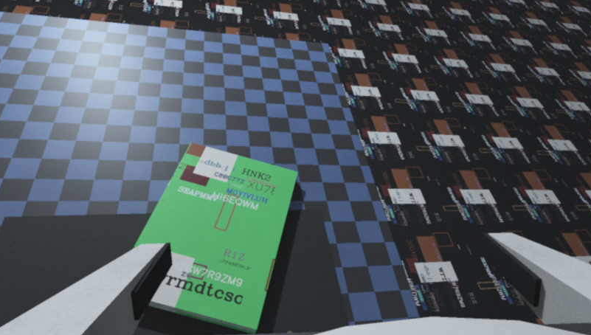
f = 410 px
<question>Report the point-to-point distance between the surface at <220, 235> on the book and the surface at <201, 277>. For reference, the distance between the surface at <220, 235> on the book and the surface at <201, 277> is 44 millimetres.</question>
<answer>Measured point to point, the surface at <220, 235> on the book and the surface at <201, 277> are 44 millimetres apart.</answer>
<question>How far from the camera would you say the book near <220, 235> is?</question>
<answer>Seen from the camera, the book near <220, 235> lies at a depth of 381 millimetres.</answer>
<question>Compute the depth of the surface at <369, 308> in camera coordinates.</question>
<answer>Seen from the camera, the surface at <369, 308> lies at a depth of 374 millimetres.</answer>
